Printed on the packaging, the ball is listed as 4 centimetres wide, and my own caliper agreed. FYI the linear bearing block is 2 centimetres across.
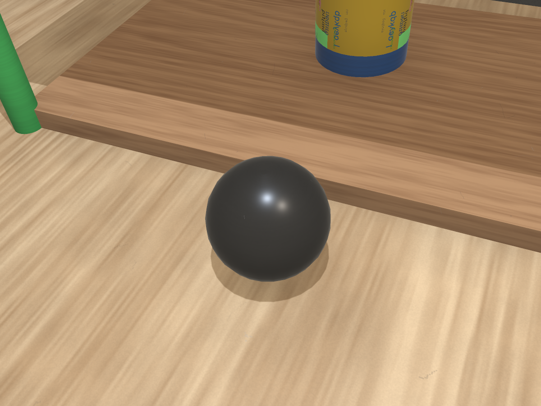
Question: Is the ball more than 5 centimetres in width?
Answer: Nope.

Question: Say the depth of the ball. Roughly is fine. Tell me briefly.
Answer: That's 16 centimetres.

